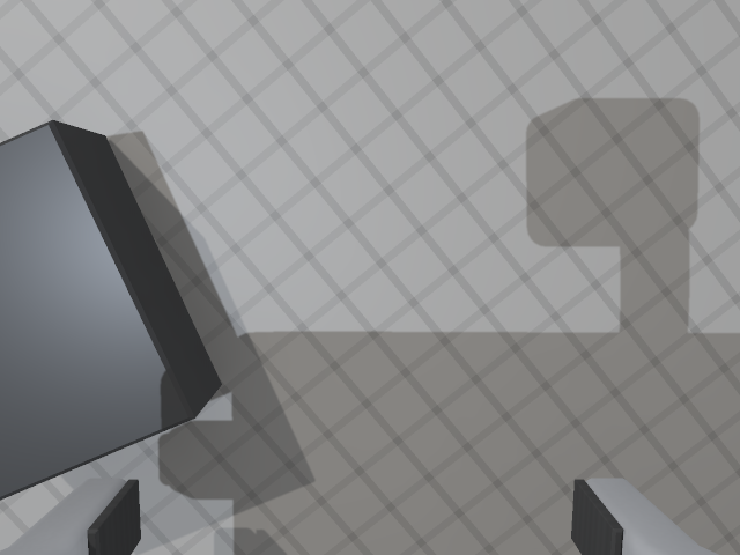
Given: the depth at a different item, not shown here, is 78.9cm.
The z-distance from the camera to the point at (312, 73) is 13cm.
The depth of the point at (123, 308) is 11.1cm.
